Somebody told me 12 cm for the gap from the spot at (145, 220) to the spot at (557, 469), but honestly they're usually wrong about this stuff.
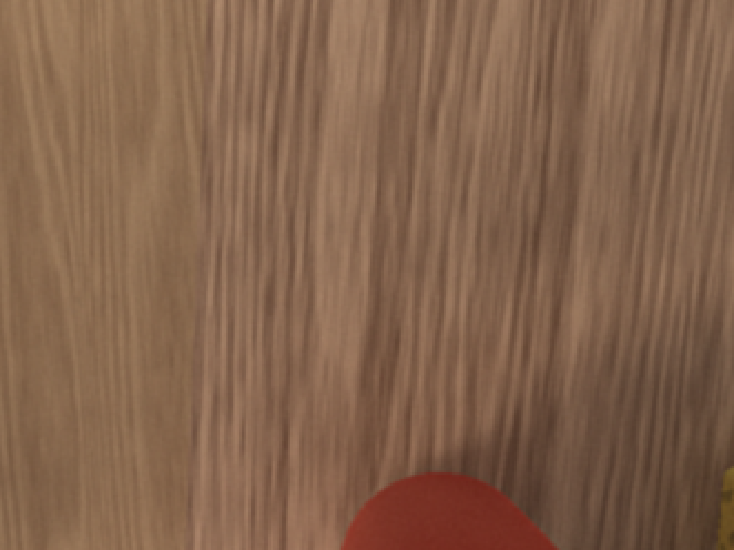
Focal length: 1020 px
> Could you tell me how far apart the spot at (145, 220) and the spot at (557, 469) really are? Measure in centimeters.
12.8
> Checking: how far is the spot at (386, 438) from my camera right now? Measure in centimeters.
27.3
